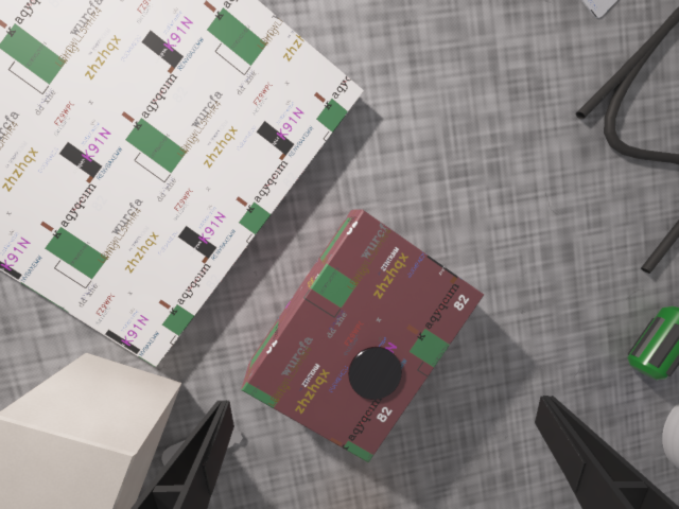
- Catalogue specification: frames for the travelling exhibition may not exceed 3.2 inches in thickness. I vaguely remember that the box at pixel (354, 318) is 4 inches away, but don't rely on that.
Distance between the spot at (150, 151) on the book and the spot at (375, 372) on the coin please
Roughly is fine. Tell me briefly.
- Straight line: 6 inches.
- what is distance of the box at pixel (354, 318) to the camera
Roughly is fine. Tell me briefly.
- Estimated at 7 inches.
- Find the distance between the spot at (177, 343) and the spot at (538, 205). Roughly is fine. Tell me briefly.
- Approximately 8 inches.
